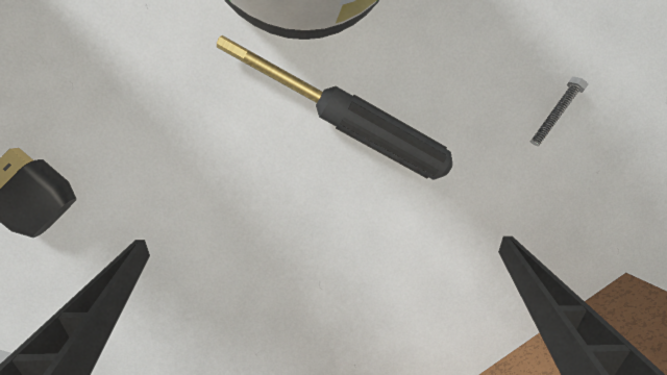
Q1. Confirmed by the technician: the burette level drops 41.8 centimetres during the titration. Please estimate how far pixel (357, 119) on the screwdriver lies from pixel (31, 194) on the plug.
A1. 11.1 centimetres.

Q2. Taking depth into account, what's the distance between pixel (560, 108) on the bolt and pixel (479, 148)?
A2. 3.2 centimetres.

